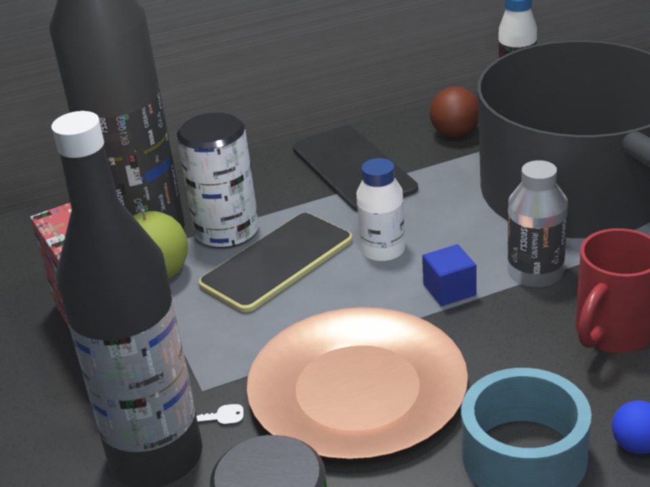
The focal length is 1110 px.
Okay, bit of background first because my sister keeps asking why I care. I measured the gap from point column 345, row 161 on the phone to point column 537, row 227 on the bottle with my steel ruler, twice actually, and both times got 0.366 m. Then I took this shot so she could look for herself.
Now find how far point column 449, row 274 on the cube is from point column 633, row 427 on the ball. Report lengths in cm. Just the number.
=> 28.8
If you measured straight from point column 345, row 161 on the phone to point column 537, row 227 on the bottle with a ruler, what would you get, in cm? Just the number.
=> 36.6
